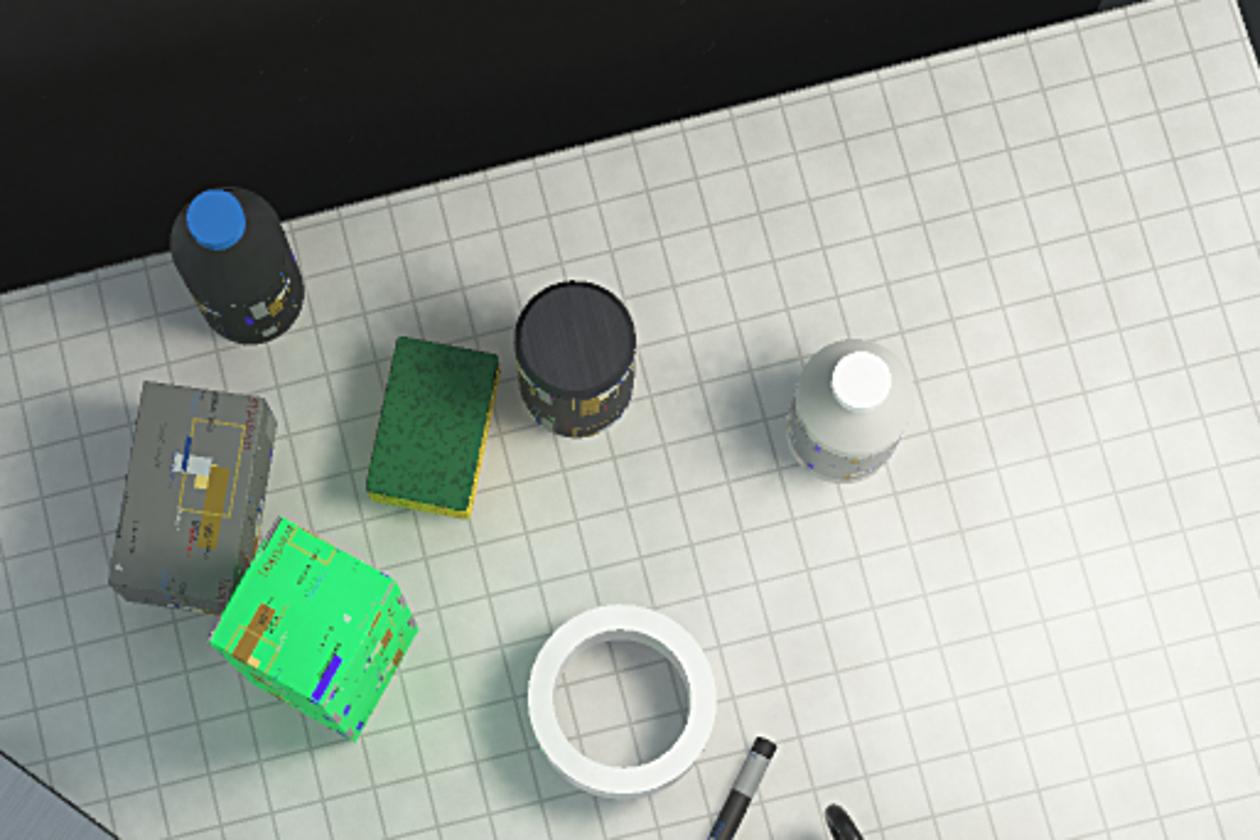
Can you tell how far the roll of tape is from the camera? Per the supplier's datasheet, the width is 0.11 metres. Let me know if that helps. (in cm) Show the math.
Actual span ~ 11.0 cm (from the question)
Opposite edges: (536, 659), (705, 744)
Span in pixels = sqrt((705 - 536)**2 + (744 - 659)**2) = 189 px
Focal length ~ 3040 px
Depth = focal length * actual span / span in pixels = 3040 * 11.0 / 189 = 176.9 cm
